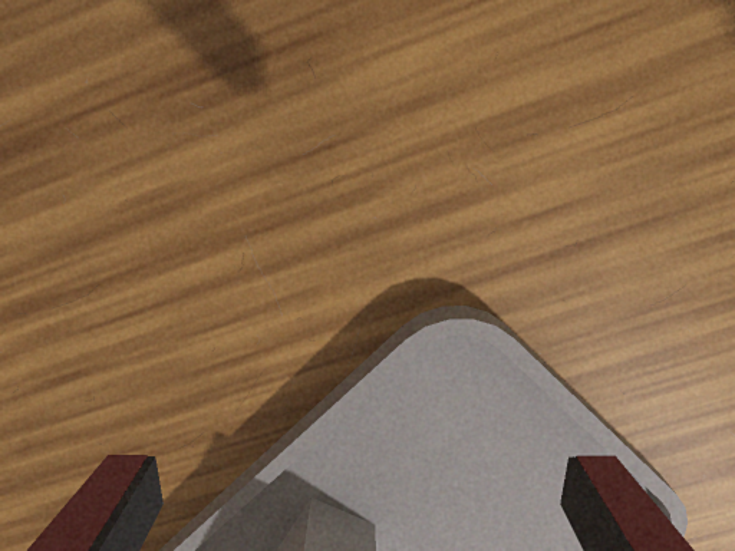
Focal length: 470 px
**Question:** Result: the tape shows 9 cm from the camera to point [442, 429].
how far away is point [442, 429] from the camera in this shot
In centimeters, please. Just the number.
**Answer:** 9

